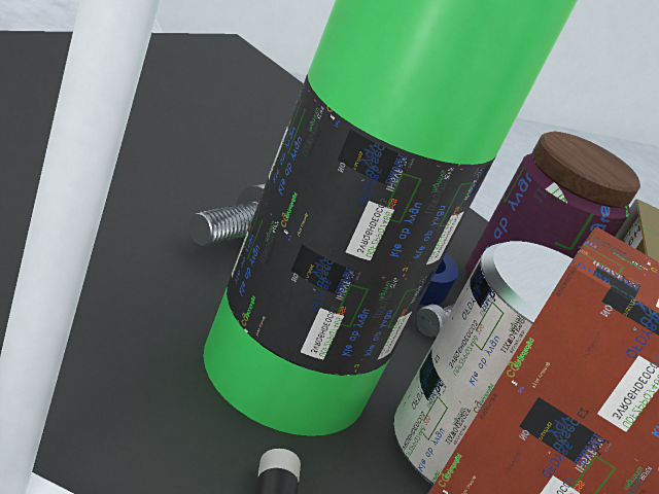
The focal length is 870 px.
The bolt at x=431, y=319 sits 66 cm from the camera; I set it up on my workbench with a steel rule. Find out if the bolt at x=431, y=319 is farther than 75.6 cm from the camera No
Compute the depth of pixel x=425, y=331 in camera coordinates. The camera is 66.6 cm from pixel x=425, y=331.
